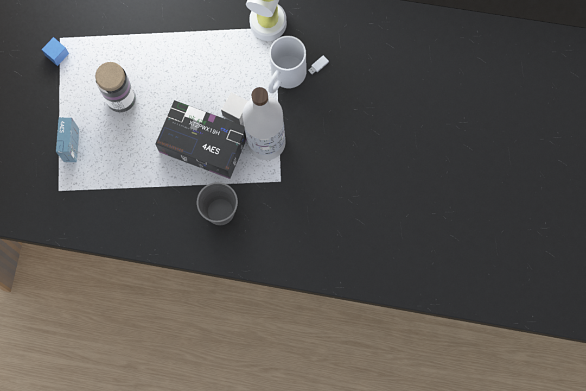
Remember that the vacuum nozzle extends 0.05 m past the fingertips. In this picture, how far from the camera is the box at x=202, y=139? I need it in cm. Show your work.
Physical size ≈ 10.9 cm
Edge pixels: (192, 164), (211, 113)
Apparent size = sqrt((211 - 192)^2 + (164 - 113)^2) = 54 px
Focal length ≈ 1220 px
Depth = focal length * physical size / apparent size = 1220 * 10.9 / 54 = 246.3 cm
